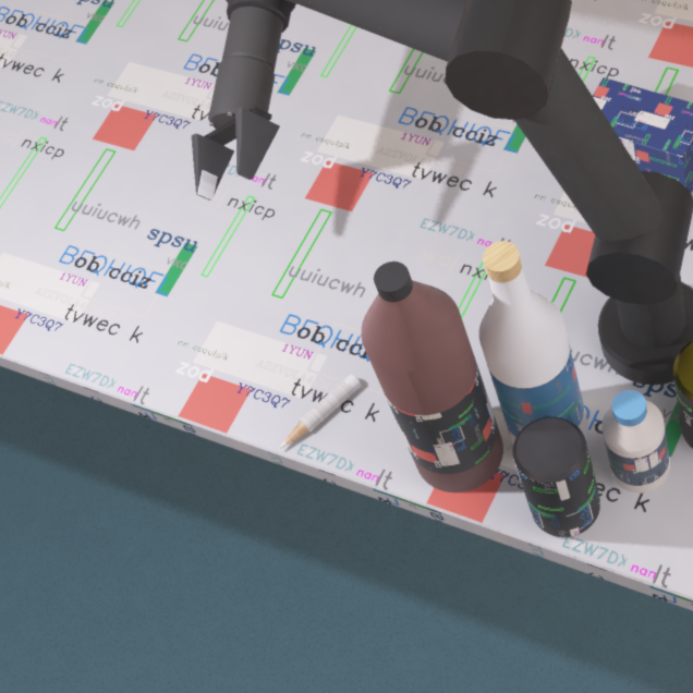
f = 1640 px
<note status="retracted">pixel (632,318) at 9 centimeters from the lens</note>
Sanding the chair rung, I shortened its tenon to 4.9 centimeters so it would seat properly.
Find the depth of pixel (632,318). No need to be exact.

approx. 153 centimeters

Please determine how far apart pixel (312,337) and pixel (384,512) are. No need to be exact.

approx. 90 centimeters

